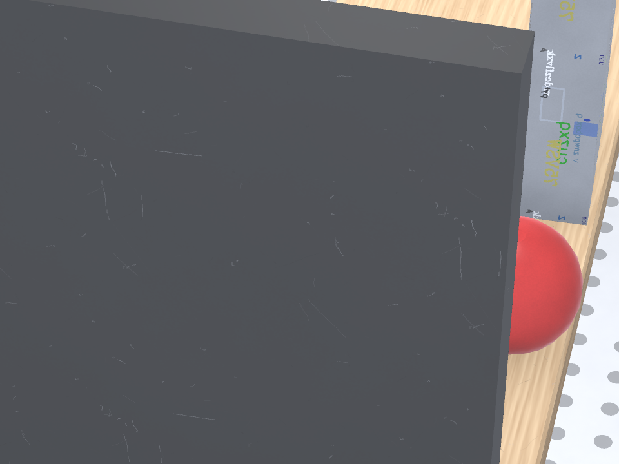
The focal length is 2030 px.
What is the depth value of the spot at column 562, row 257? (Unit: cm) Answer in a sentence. Seen from the camera, the spot at column 562, row 257 lies at a depth of 100.6 cm.
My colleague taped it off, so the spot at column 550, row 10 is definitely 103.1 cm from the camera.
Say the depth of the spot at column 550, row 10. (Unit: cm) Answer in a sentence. Relative to the camera, the spot at column 550, row 10 sits at a depth of 103.1 cm.
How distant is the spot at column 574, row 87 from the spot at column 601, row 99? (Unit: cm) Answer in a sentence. A straight line from the spot at column 601, row 99 to the spot at column 574, row 87 would be 1.8 cm long.
